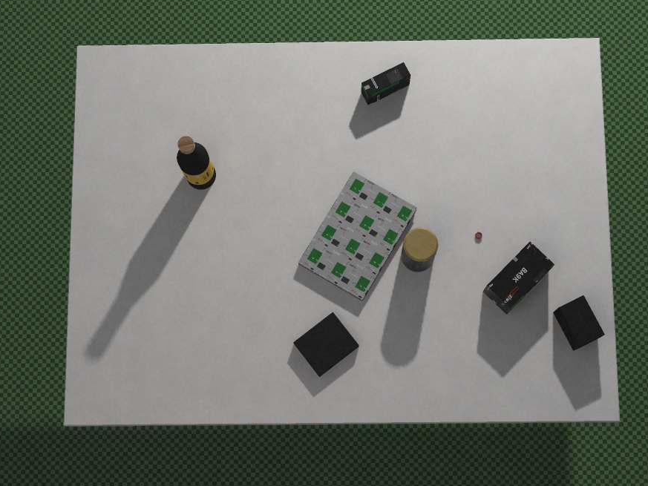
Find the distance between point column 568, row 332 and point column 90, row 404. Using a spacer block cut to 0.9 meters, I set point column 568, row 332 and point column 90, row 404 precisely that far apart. 0.9 meters
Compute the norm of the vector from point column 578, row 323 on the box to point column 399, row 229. roughly 0.4 meters
